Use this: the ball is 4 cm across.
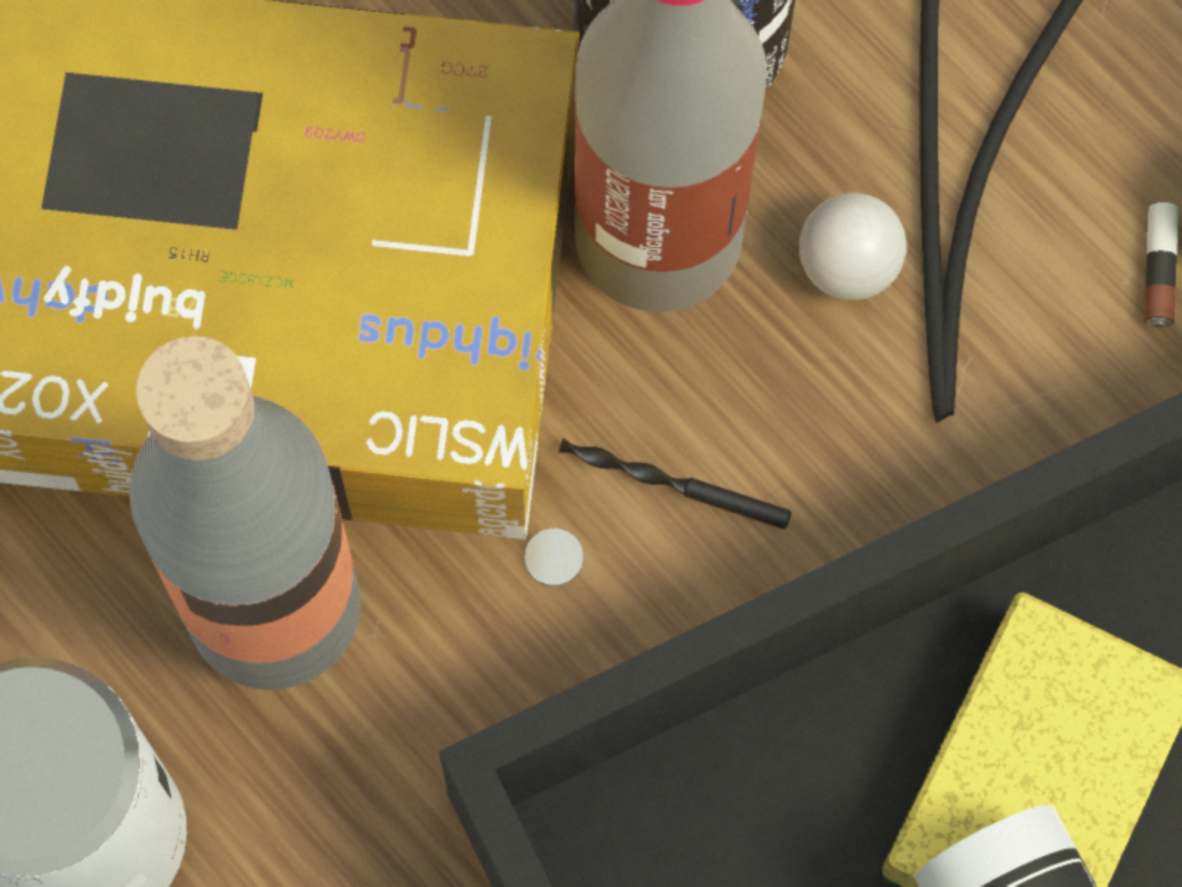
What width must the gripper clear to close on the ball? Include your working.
Actual size ~ 4.0 cm (from the question)
There's nothing to calculate: the width is 4.0 cm.
